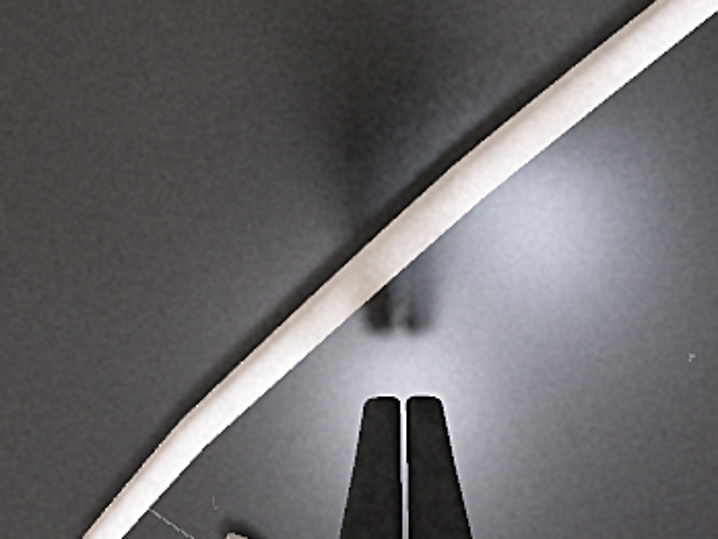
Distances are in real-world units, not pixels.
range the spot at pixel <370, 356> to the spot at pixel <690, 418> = 6 centimeters
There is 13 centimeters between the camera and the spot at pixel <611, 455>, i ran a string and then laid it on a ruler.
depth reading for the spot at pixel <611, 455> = 13 centimeters
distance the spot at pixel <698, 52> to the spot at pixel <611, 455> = 7 centimeters
